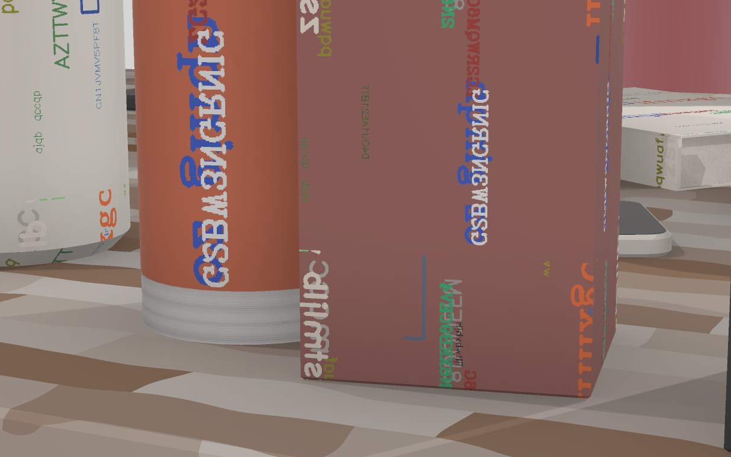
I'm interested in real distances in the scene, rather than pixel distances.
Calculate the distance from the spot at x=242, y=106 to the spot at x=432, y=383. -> ~9.2 cm
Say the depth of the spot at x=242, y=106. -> ~41.3 cm
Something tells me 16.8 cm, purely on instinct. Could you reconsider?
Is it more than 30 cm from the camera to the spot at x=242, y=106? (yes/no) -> yes
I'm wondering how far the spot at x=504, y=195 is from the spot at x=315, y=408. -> ~6.8 cm
